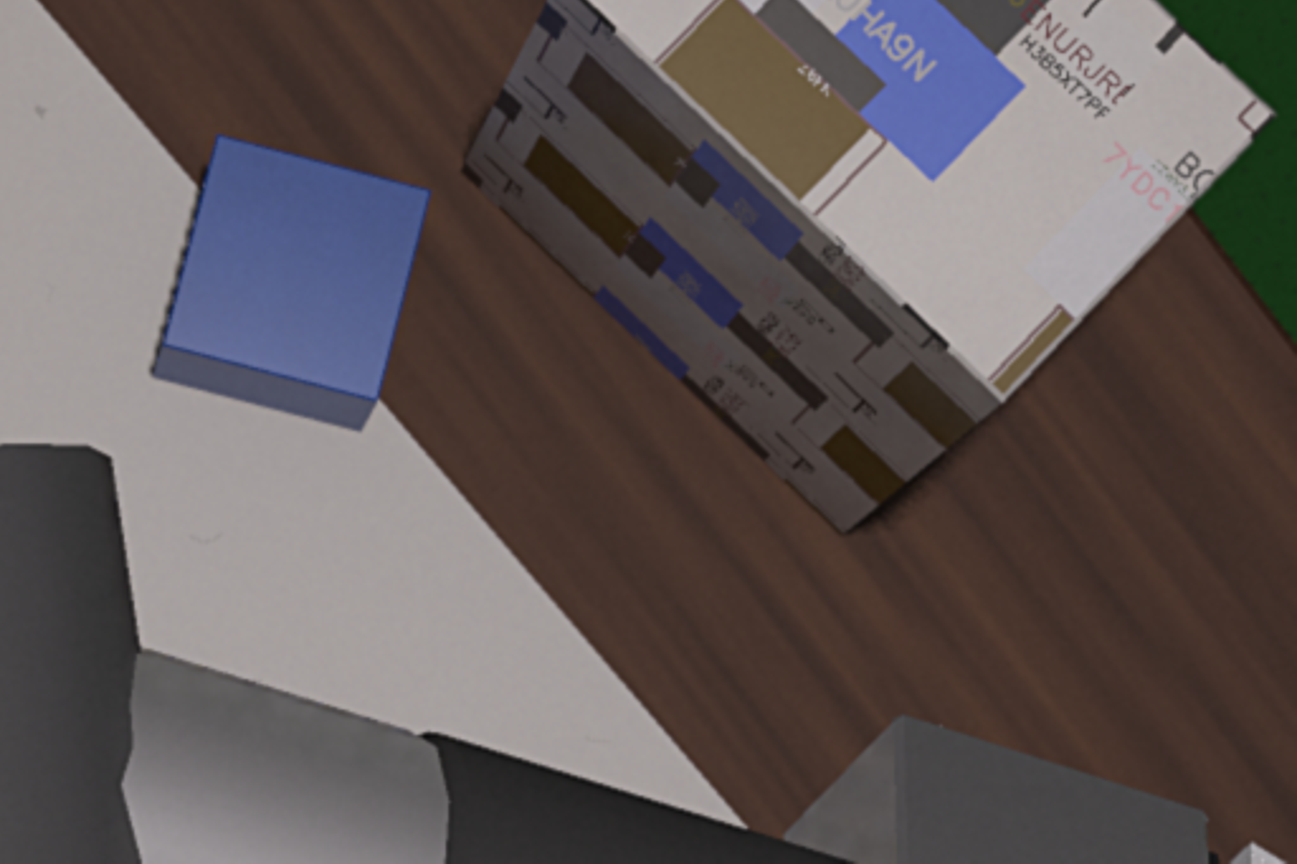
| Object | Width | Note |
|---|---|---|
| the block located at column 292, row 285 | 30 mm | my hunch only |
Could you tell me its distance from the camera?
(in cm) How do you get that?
True size: about 3.8 cm
Edge pixels: (186, 256), (400, 312)
Apparent size = sqrt((400 - 186)^2 + (312 - 256)^2) = 221 px
Focal length: about 6480 px
Distance from the camera = focal length * true size / apparent size = 6480 * 3.8 / 221 = 111.4 cm
